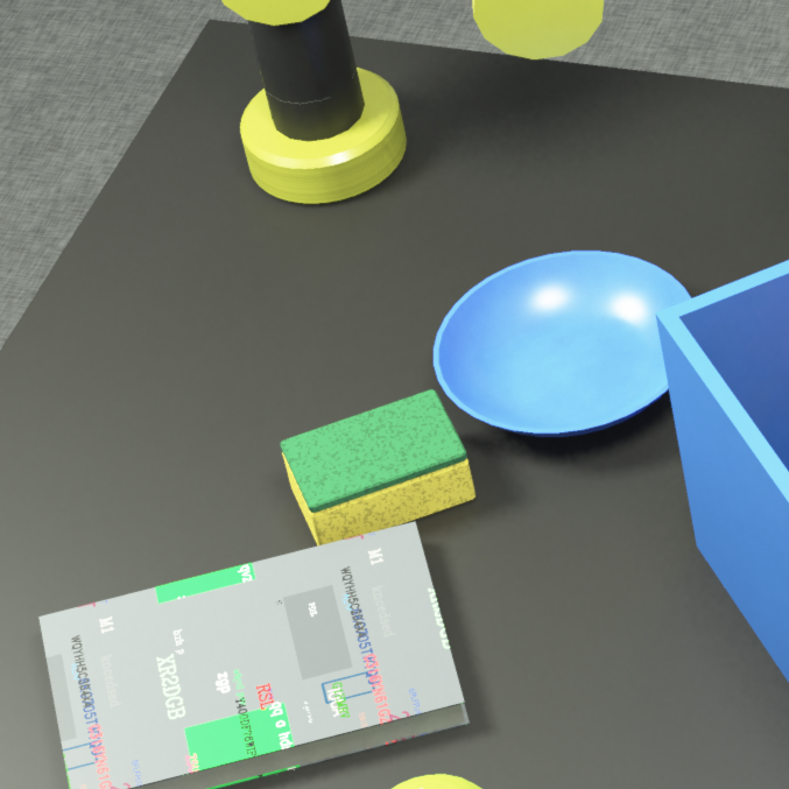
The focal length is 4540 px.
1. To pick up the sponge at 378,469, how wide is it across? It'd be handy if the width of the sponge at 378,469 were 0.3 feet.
Looks like 0.2 feet.
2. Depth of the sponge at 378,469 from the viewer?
That's 8.1 feet.
